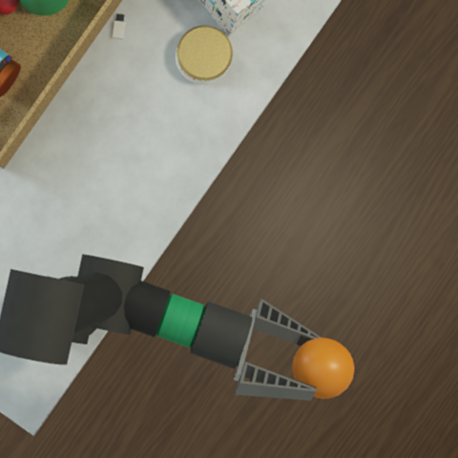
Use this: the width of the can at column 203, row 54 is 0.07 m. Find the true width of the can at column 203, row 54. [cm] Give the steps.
Real size = 7.0 cm (given)
There's nothing to calculate: the width is 7.0 cm.
